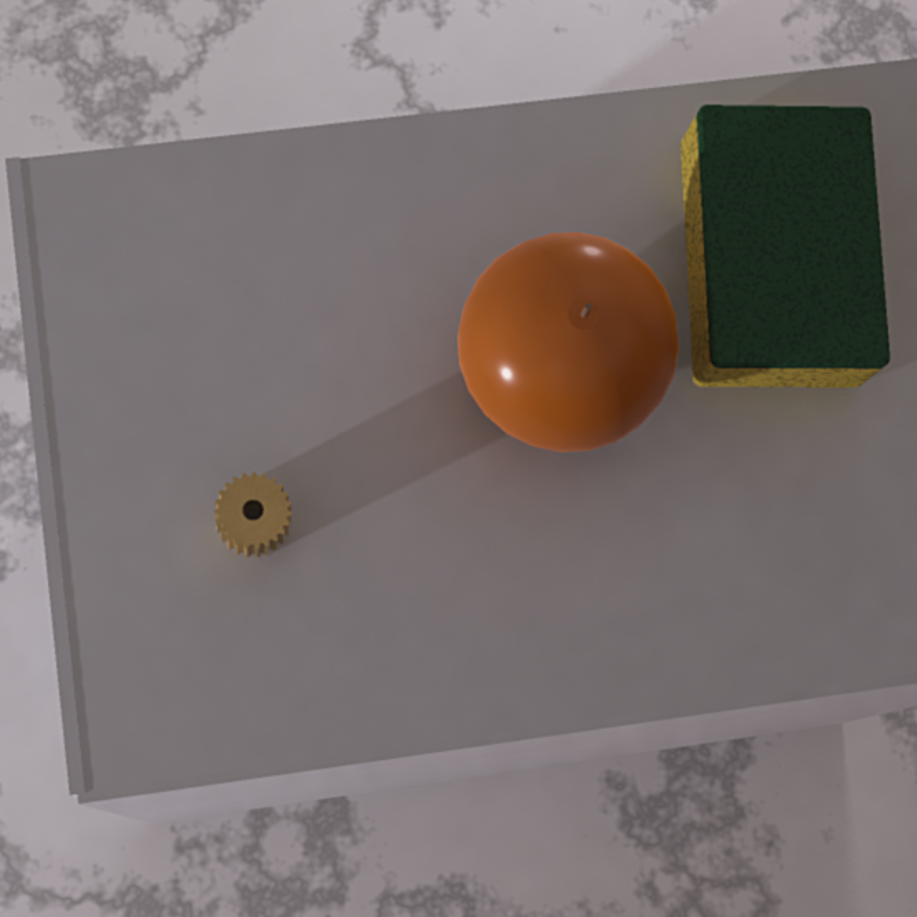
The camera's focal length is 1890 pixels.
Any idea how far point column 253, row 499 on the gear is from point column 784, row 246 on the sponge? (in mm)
around 225mm

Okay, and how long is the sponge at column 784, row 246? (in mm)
around 110mm

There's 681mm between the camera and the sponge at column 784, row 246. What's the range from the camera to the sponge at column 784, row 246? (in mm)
681mm

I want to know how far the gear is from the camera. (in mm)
around 660mm

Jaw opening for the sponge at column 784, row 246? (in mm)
around 70mm

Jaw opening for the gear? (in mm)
around 26mm

